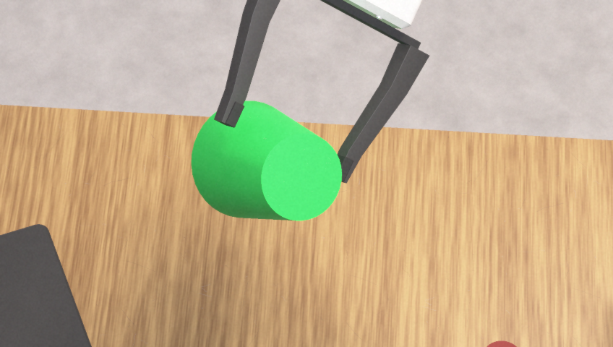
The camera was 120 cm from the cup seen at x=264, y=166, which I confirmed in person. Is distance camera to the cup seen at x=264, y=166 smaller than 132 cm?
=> yes
